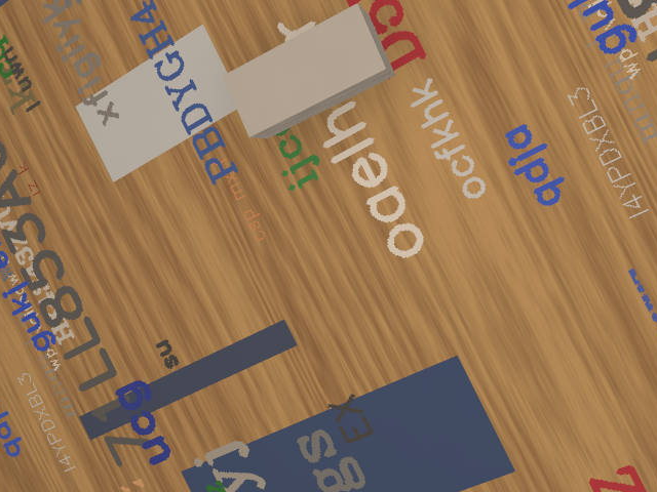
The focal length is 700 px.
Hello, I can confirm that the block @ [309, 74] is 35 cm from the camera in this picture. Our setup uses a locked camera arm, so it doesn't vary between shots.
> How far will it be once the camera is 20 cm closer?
That would be 15 cm.
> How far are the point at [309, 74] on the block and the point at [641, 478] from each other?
Straight line: 26.7 cm.
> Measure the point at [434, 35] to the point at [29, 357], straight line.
31.8 cm
